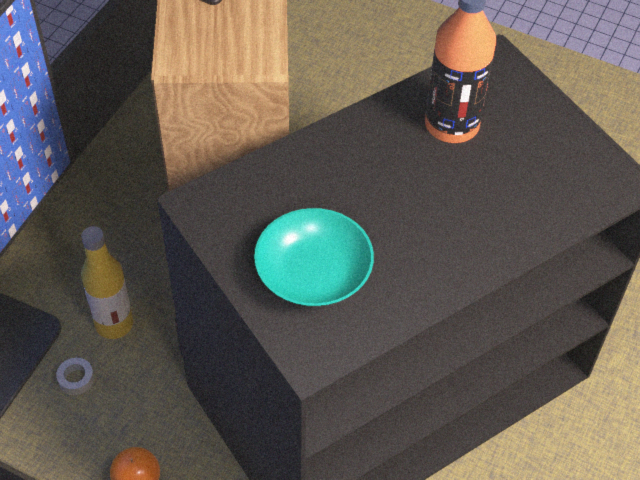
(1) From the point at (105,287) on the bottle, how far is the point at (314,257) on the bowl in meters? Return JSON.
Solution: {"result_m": 0.47}
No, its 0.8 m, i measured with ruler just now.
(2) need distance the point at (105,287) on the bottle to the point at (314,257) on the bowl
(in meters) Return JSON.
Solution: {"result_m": 0.8}
